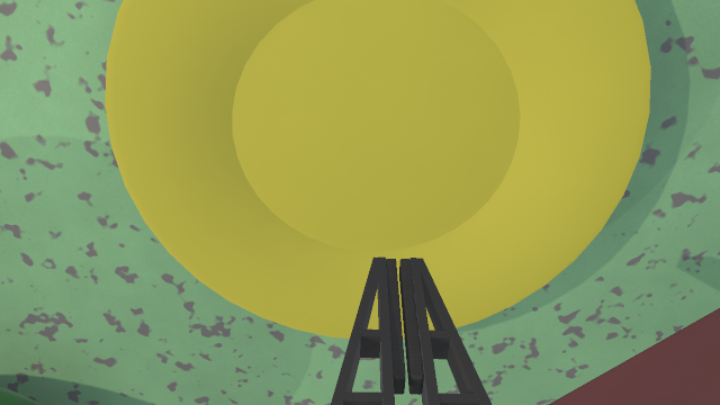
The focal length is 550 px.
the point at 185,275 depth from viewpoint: 25 centimeters
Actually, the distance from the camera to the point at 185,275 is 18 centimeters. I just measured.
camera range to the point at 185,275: 18 centimeters
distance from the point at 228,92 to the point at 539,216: 9 centimeters
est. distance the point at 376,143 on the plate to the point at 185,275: 8 centimeters
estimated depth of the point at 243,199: 16 centimeters
